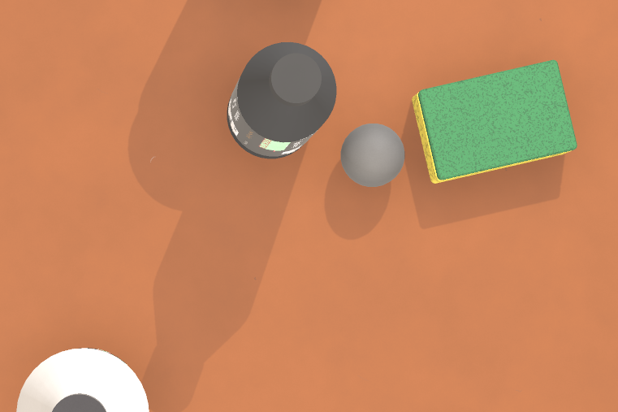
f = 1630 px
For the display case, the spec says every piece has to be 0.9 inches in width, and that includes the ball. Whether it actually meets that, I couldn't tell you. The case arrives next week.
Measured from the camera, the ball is 42.6 inches away.
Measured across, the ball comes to 1.6 inches.
